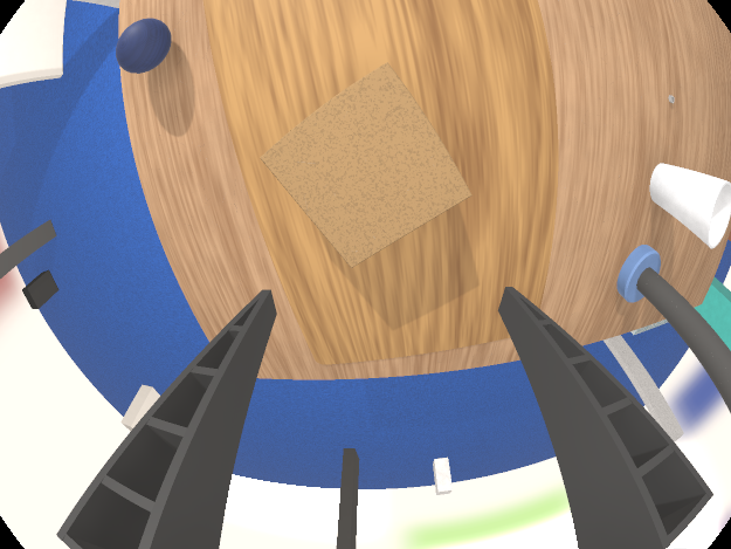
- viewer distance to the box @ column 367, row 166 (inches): 7
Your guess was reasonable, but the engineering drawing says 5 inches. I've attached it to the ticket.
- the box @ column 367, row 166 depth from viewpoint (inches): 5
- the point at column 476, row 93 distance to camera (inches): 5
